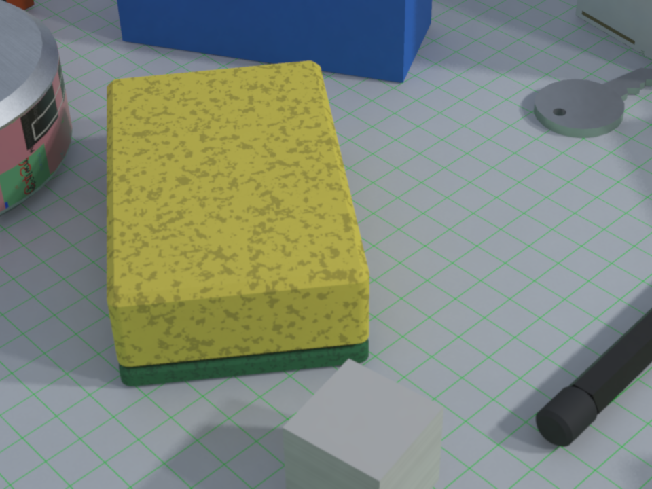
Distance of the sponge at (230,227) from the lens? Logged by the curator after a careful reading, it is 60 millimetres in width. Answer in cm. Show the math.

Real size = 6.0 cm (as stated)
Edges: (107, 234), (354, 209)
Size in the image = sqrt((354 - 107)^2 + (234 - 209)^2) = 248 px
Focal length: about 1260 px
Distance = focal length * real size / size in the image = 1260 * 6.0 / 248 = 30.5 cm
